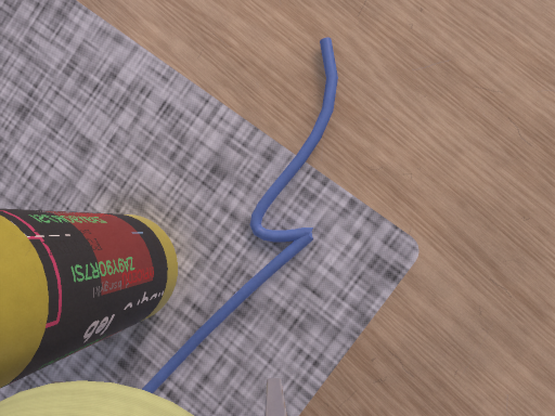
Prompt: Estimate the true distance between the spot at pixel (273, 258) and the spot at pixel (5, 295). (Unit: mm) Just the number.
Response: 144

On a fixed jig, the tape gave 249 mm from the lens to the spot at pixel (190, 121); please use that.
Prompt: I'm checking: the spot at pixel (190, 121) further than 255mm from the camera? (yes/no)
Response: no

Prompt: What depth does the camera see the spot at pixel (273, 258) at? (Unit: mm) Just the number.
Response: 237

